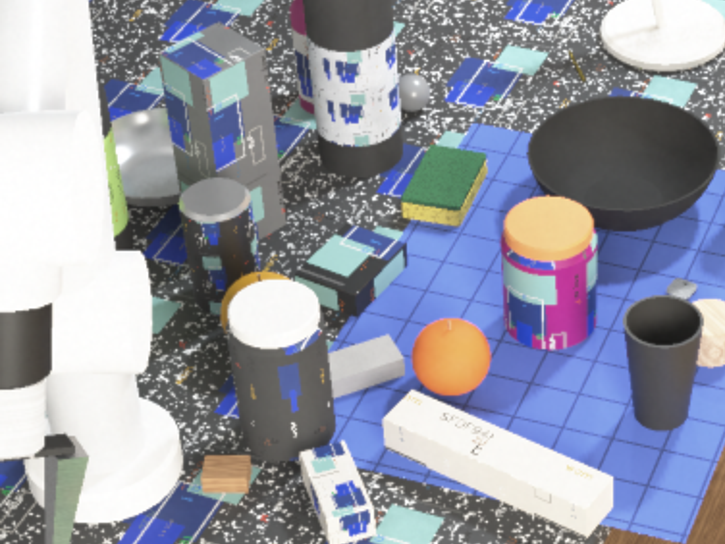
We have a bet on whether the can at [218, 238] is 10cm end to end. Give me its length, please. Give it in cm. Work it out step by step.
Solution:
Distance ≈ 197.5 cm
Opposite edges: (210, 178), (228, 288)
Apparent size = sqrt((228 - 210)^2 + (288 - 178)^2) = 111 px
Focal length ≈ 2110 px
Real size = distance * apparent size / focal length = 197.5 * 111 / 2110 = 10.4 cm
